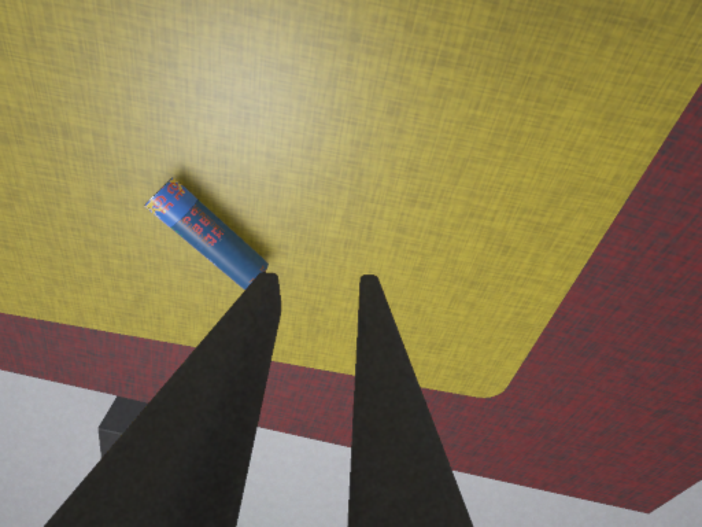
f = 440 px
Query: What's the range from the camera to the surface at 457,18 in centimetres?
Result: approximately 18.2 centimetres
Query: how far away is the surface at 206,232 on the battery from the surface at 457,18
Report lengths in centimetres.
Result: approximately 15.6 centimetres
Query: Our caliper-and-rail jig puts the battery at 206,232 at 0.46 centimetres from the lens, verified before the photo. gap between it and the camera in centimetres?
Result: 0.46 centimetres can't be right. It looks like about 23 centimetres.
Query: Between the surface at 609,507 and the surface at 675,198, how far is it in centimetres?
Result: approximately 253.3 centimetres
